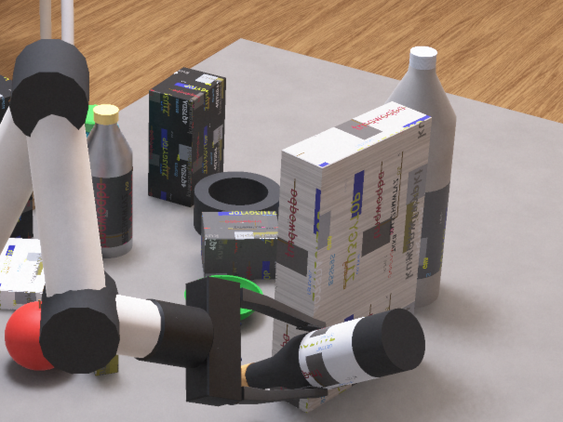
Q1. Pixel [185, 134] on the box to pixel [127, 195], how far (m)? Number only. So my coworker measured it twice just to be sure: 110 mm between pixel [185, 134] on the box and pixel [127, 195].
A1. 0.11

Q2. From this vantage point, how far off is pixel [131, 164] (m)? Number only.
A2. 1.56

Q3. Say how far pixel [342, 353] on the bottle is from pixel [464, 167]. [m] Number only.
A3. 0.58

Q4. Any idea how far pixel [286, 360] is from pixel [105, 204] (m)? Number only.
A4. 0.34

